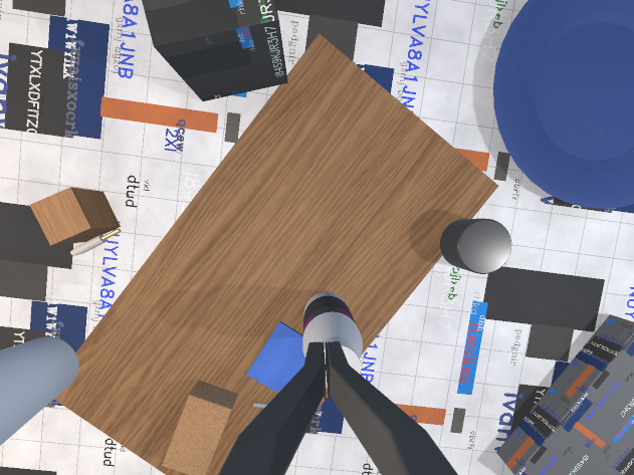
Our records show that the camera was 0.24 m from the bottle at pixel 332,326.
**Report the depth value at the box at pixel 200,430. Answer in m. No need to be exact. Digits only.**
0.31

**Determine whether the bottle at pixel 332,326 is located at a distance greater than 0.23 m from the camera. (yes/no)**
Yes

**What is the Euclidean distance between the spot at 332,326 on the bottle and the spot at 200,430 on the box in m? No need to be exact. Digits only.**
0.21

